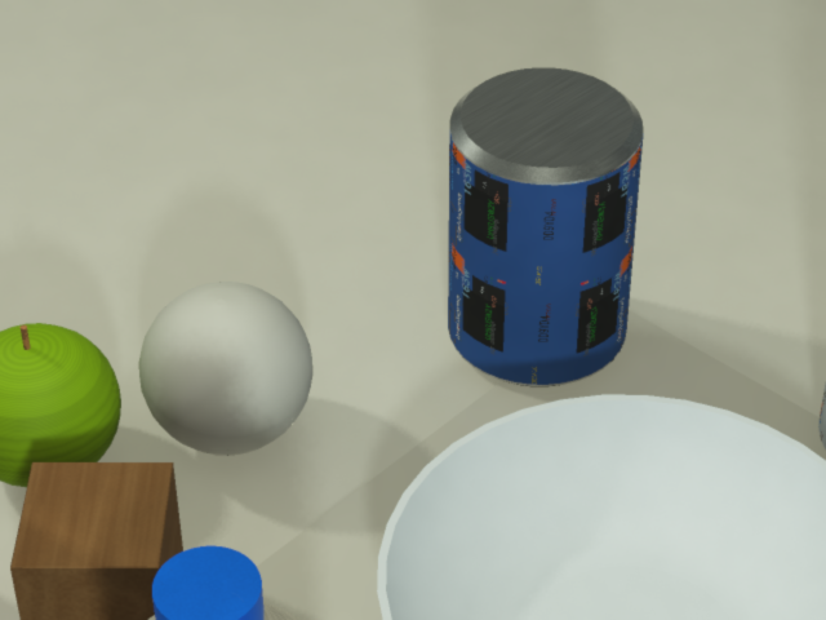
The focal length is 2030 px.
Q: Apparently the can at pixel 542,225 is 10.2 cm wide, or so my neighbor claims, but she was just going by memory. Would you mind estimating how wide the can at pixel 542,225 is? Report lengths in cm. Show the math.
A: Distance from the camera ~ 78.8 cm
Endpoints: (450, 226), (634, 228)
Apparent span = sqrt((634 - 450)**2 + (228 - 226)**2) = 184 px
True span = distance from the camera * apparent span / focal length = 78.8 * 184 / 2030 = 7.1 cm
